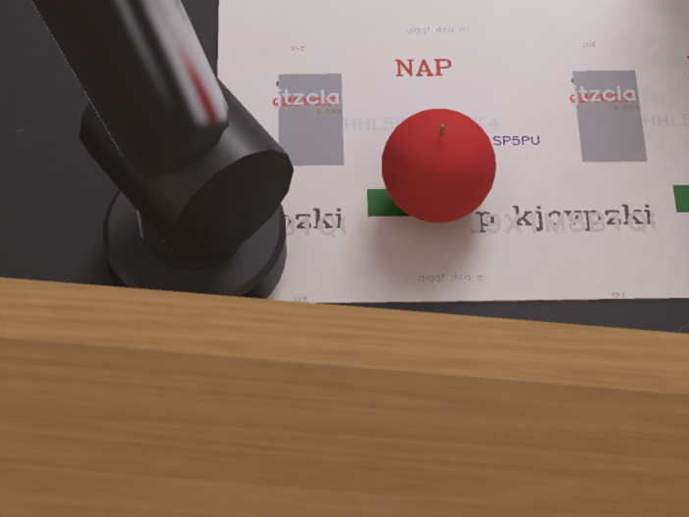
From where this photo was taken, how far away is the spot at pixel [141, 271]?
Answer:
1152 mm
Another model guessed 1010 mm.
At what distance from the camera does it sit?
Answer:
1152 mm
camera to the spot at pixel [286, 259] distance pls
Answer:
1199 mm
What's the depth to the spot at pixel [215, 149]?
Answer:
1051 mm
